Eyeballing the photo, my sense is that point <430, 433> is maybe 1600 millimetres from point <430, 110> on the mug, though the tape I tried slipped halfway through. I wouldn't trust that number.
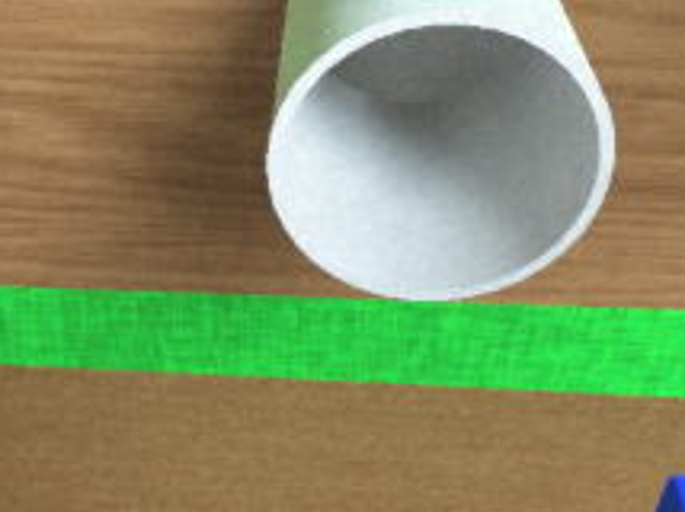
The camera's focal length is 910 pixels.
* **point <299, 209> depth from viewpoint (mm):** 227
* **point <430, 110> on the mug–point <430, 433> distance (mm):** 1388
